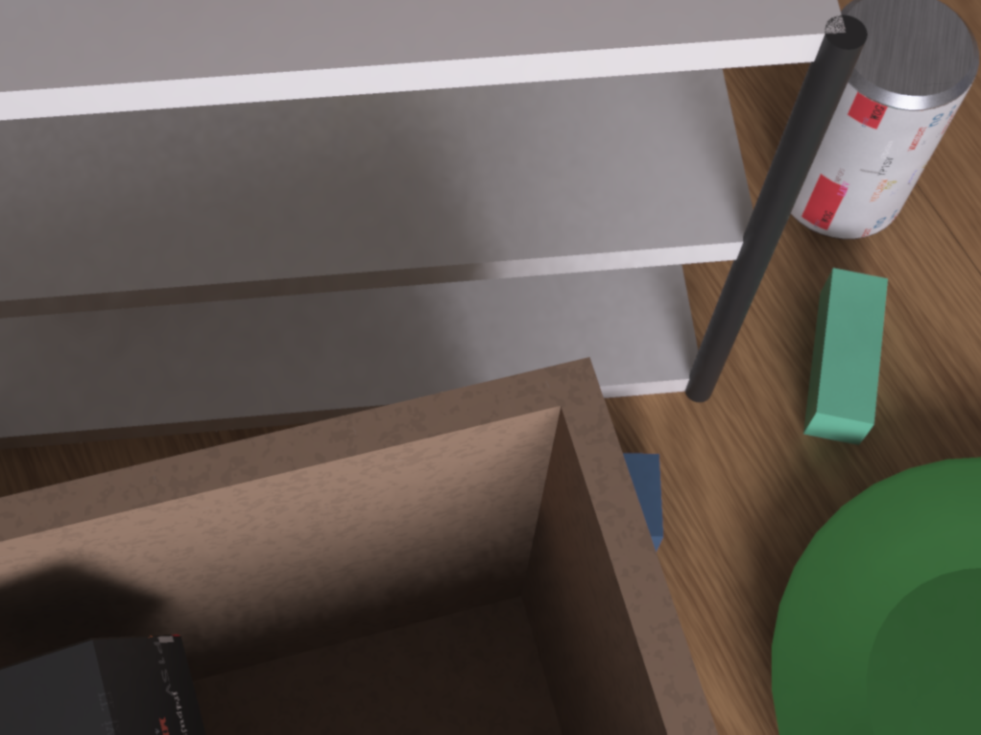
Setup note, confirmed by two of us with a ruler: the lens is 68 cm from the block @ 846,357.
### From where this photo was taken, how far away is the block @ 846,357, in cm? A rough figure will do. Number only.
68

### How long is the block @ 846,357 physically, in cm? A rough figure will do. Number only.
8

